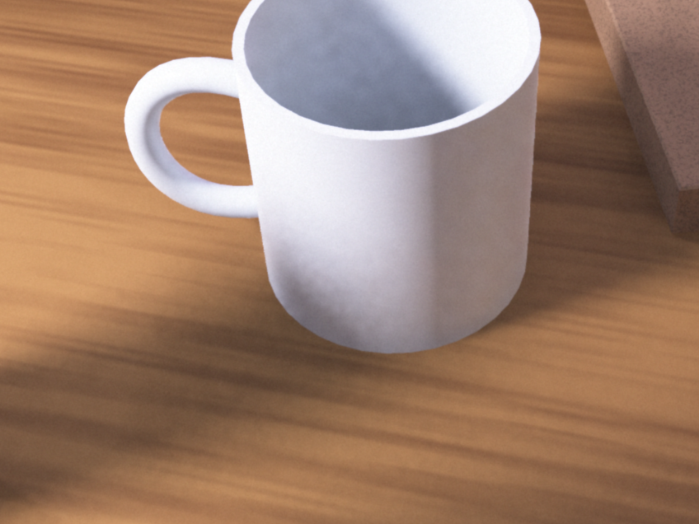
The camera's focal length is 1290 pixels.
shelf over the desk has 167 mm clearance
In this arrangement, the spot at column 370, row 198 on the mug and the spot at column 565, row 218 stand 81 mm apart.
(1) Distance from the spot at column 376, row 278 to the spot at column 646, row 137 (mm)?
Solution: It comes to 95 mm.
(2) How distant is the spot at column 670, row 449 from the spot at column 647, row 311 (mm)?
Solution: It comes to 39 mm.
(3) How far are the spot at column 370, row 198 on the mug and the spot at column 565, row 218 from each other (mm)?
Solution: From what you told me, 81 mm.
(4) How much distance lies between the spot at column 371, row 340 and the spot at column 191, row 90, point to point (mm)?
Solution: 70 mm
